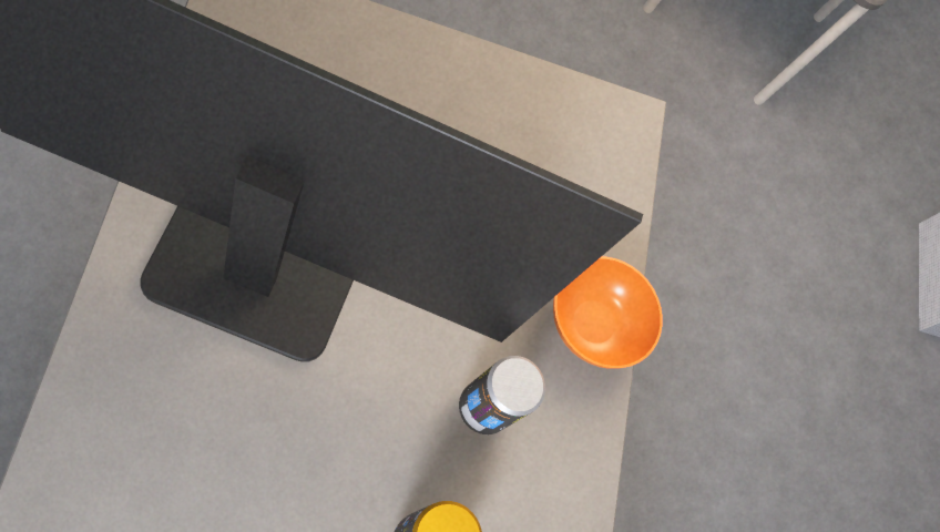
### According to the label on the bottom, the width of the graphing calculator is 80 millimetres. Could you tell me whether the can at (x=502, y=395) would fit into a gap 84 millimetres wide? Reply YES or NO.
YES

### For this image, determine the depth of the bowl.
1197 millimetres

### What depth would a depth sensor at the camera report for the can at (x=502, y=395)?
993 millimetres

